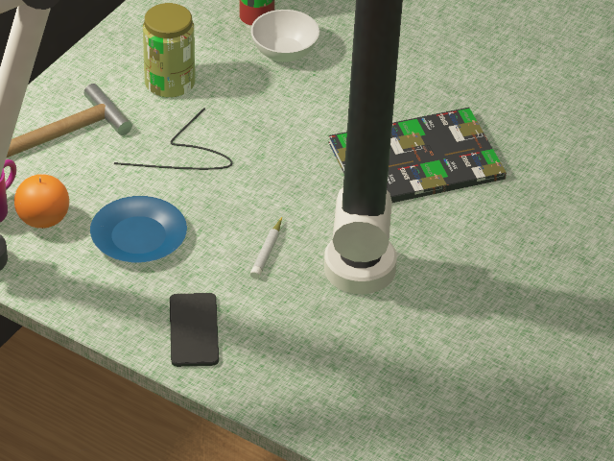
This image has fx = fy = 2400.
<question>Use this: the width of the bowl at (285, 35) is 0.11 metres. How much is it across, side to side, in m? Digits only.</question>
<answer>0.11</answer>
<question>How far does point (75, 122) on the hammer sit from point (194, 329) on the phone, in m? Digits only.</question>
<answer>0.49</answer>
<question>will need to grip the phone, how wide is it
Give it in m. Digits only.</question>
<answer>0.07</answer>
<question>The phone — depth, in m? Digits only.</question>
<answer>3.52</answer>
